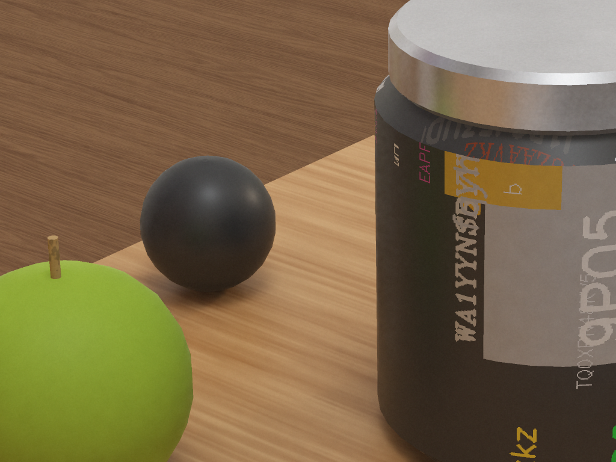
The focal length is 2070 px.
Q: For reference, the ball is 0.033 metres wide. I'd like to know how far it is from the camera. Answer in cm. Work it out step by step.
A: True size = 3.3 cm (from the question)
Opposite edges: (140, 223), (275, 223)
Size in pixels = 275 − 140 = 135 px
Depth = focal length × true size / size in pixels = 2070 × 3.3 / 135 = 50.6 cm
